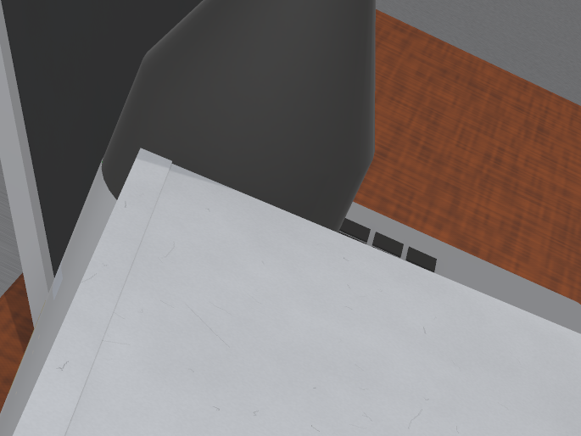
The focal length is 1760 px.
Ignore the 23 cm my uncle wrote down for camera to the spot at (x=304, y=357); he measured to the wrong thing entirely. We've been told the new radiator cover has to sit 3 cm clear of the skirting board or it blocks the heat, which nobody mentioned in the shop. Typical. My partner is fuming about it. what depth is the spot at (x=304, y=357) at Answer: 43 cm.
